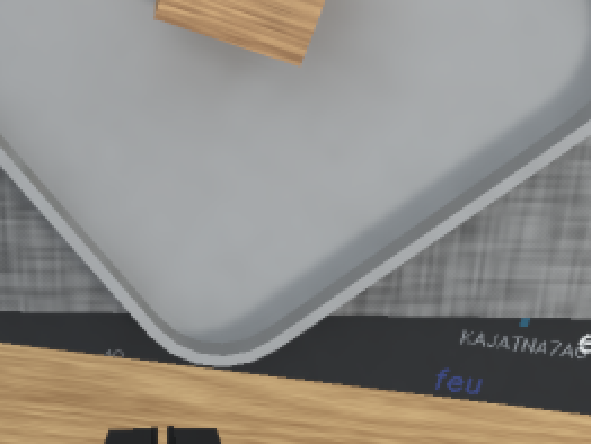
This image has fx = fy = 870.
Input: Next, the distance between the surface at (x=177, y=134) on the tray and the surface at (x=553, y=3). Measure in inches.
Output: Close to 6.9 inches.
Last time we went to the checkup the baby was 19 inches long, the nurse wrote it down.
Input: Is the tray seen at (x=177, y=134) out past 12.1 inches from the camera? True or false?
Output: True
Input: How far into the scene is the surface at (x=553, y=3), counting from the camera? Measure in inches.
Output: About 16 inches.
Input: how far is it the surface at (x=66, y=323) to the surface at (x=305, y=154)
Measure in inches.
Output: Straight line: 5.8 inches.
